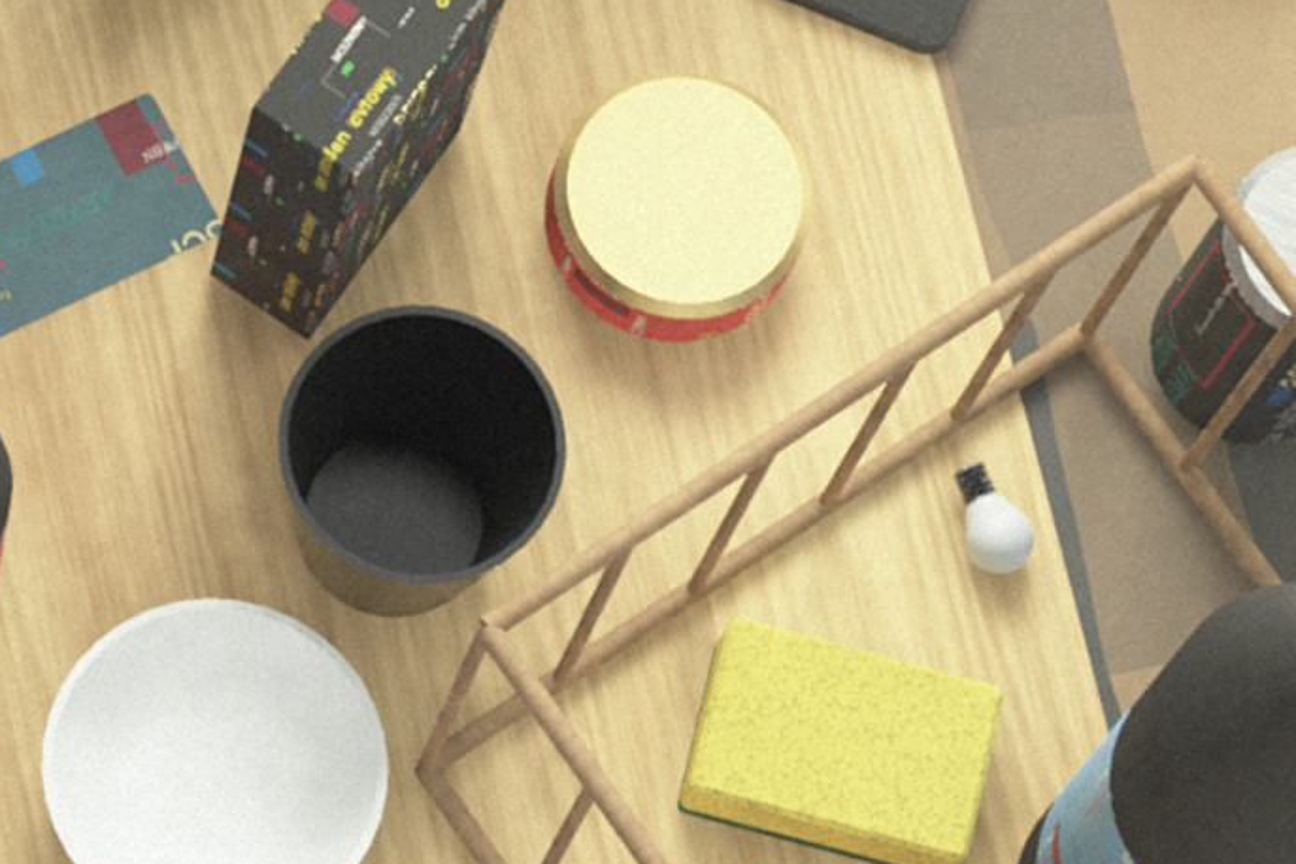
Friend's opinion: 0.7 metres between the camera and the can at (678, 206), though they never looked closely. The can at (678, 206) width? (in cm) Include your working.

Depth ≈ 231.3 cm
Edges: (560, 148), (793, 265)
Size in pixels = √((793 - 560)² + (265 - 148)²) = 261 px
Focal length ≈ 7110 px
Physical size = depth × size in pixels / focal length = 231.3 × 261 / 7110 = 8.5 cm
